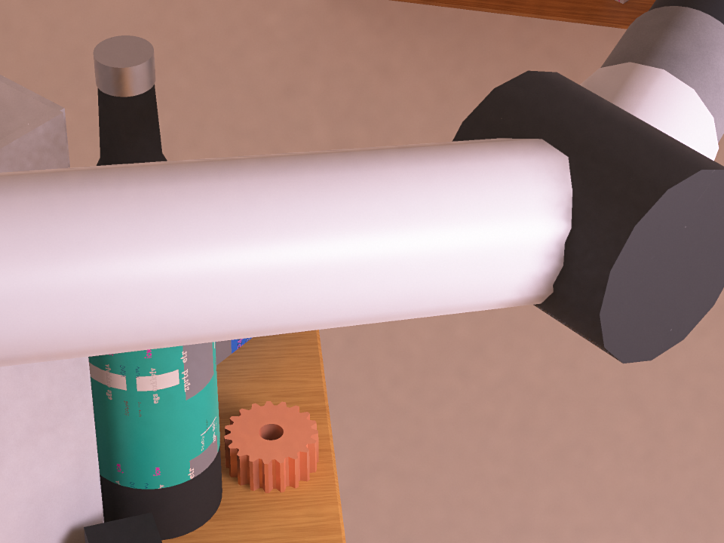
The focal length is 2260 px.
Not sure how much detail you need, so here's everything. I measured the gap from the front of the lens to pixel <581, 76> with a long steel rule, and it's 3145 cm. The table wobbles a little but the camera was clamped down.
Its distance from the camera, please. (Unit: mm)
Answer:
Roughly 3145 mm. The 3145 cm figure must have the wrong number or unit.
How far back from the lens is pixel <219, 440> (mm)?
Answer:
1274 mm
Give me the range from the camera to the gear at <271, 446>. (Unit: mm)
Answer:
1302 mm
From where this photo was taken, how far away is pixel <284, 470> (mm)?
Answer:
1298 mm
